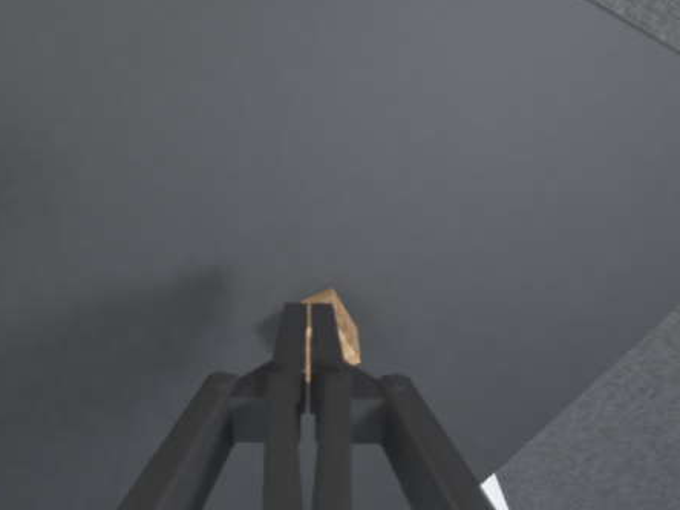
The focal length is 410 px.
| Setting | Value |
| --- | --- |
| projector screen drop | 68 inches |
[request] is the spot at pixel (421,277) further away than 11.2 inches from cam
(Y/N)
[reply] N.
